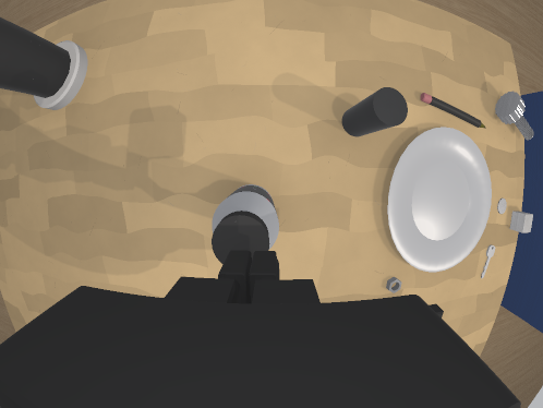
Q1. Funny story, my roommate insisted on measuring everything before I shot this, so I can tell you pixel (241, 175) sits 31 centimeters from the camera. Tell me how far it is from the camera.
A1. 31 centimeters.

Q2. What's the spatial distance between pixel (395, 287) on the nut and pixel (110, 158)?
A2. 45.3 centimeters.

